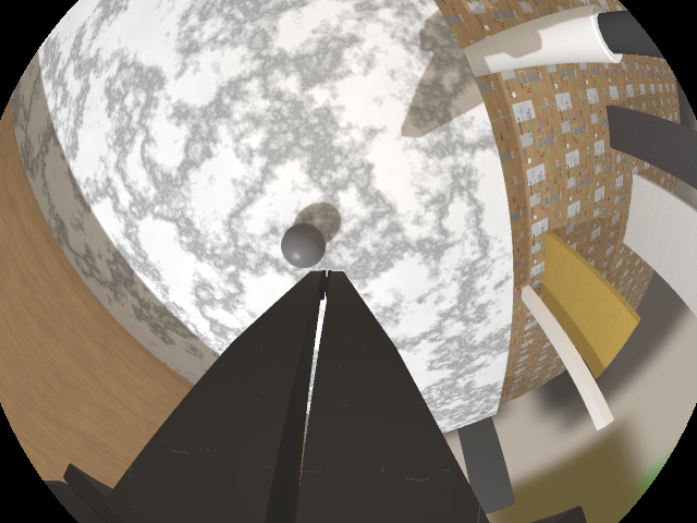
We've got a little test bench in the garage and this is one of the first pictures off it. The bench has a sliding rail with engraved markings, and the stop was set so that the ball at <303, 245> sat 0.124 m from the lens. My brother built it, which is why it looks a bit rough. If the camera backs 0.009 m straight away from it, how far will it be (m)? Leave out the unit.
0.133

